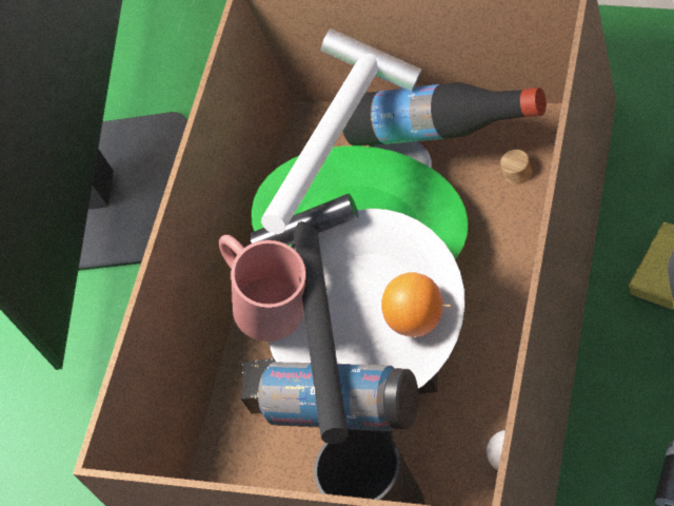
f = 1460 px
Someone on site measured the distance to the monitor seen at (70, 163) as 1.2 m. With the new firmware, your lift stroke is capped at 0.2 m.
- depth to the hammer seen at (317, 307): 1 m
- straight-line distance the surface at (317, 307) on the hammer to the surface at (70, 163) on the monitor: 0.3 m
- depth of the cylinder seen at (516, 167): 1.2 m
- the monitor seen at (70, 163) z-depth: 1.2 m
